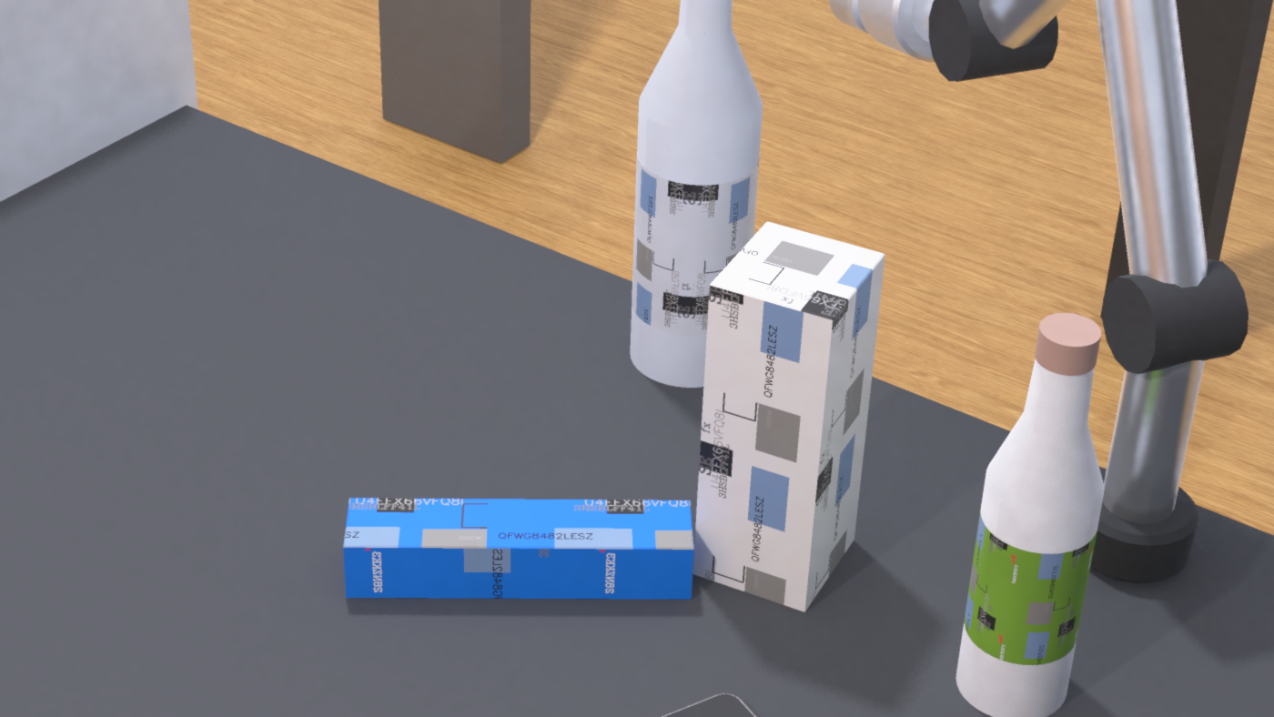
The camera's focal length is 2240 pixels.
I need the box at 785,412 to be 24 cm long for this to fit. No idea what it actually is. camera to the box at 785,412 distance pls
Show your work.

Real span ≈ 21.2 cm
Edges: (761, 597), (801, 231)
Apparent span = √((801 − 761)² + (597 − 231)²) = 368 px
Depth = focal length × real span ÷ apparent span = 2240 × 21.2 ÷ 368 = 129.0 cm
